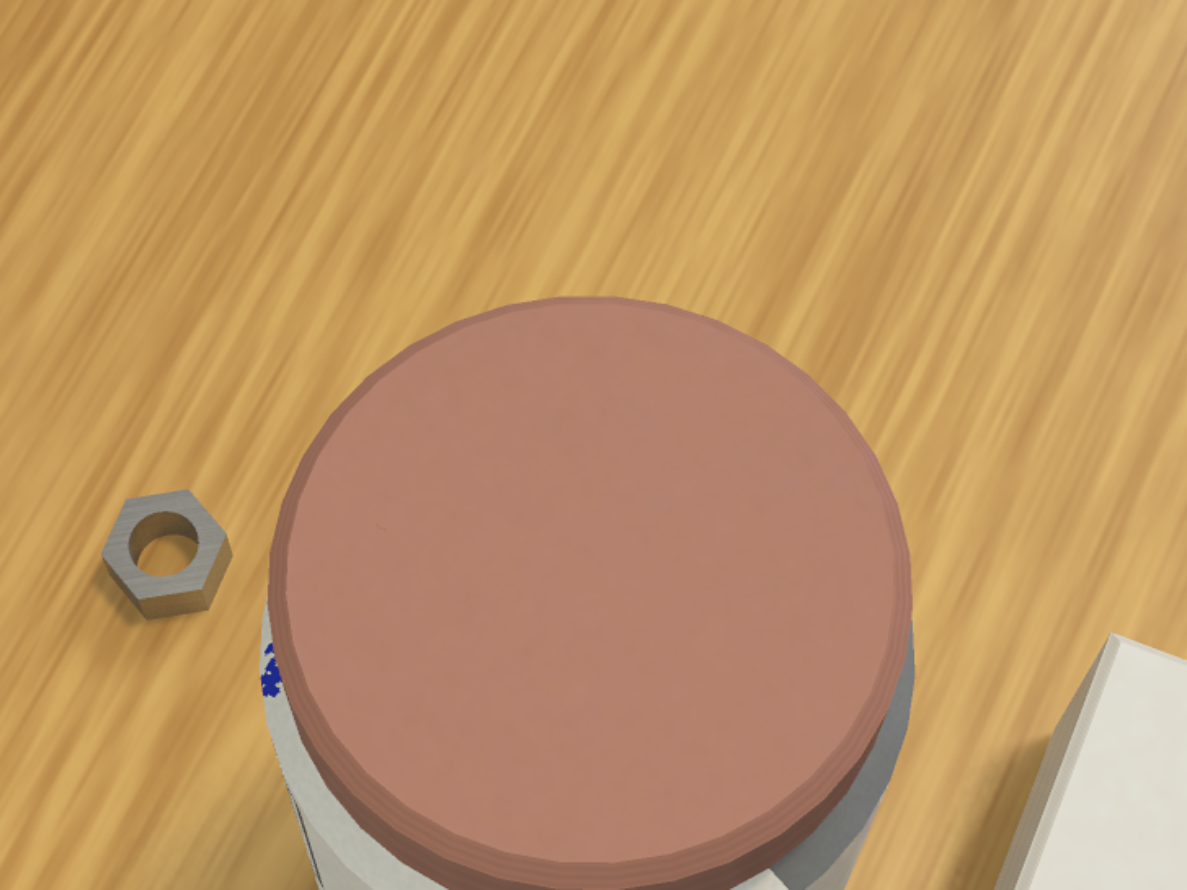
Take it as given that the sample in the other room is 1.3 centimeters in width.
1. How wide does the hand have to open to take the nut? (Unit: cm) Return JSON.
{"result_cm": 1.8}
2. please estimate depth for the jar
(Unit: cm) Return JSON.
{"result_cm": 23.2}
